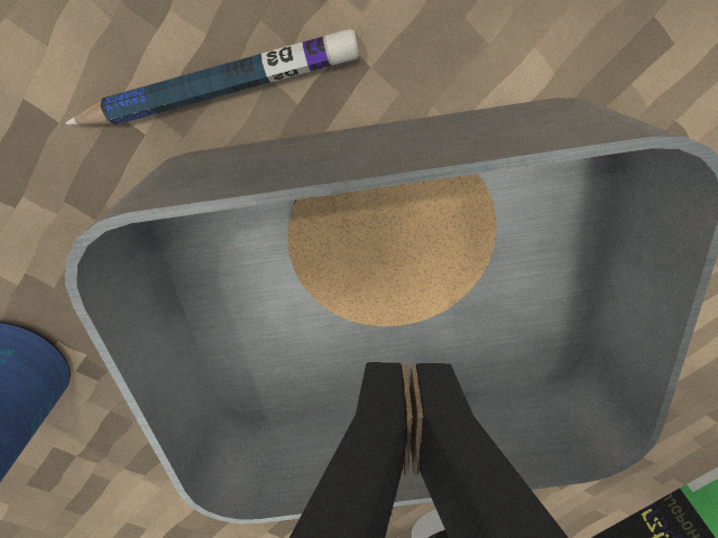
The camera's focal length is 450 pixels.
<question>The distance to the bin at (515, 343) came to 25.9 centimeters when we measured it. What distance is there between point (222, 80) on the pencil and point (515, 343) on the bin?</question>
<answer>Around 20.4 centimeters</answer>
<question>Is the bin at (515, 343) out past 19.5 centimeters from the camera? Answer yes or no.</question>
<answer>Yes</answer>
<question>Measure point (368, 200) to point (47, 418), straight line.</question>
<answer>Around 24.4 centimeters</answer>
